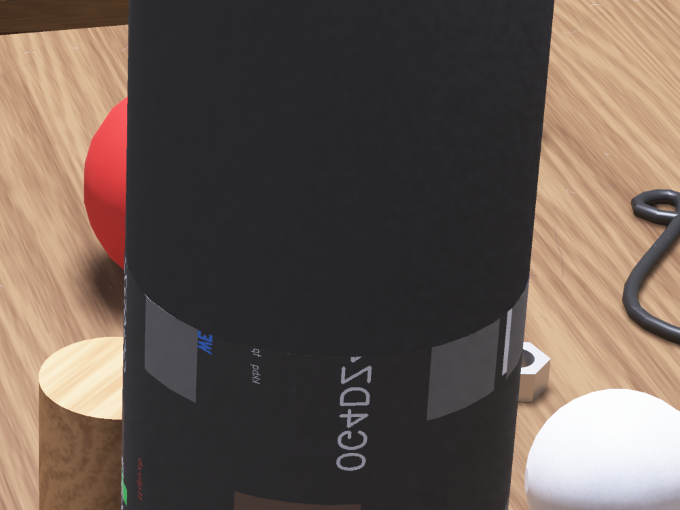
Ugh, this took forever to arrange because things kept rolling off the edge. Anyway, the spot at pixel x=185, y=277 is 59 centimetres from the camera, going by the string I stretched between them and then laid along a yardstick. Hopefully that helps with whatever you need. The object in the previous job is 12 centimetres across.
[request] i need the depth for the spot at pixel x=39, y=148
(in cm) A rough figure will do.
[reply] 101 centimetres from the camera.
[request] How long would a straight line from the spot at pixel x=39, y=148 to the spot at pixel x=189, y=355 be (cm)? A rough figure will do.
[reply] I get 43 centimetres.
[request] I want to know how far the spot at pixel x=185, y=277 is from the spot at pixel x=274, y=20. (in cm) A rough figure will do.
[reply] Straight line: 7 centimetres.
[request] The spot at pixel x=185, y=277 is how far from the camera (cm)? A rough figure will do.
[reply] It's 59 centimetres away.
